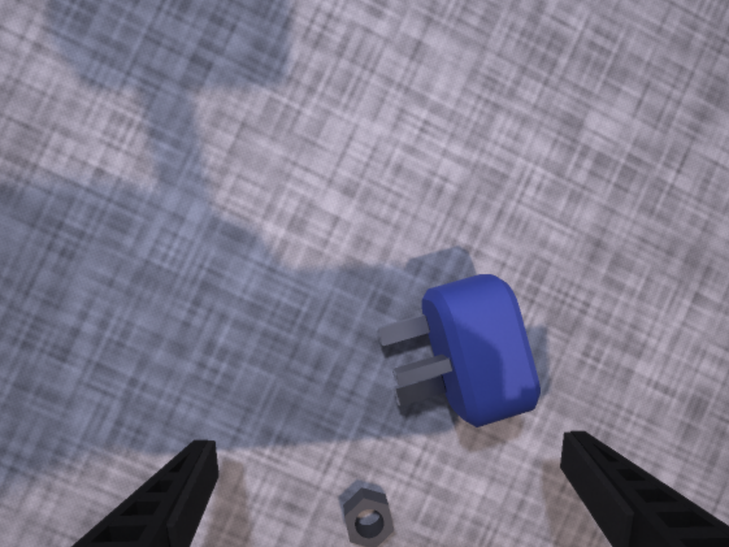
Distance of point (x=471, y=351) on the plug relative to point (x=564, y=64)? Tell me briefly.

It's about 11.8 cm.

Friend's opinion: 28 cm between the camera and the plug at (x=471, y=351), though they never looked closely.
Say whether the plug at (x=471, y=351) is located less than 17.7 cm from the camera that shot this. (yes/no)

yes

